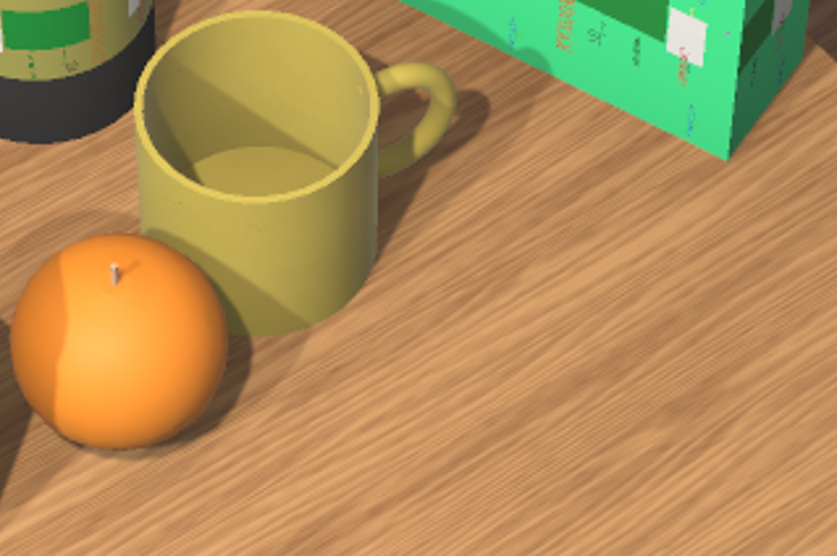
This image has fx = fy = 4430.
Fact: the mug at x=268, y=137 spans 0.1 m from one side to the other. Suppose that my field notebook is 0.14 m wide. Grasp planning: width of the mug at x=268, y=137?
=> 0.1 m
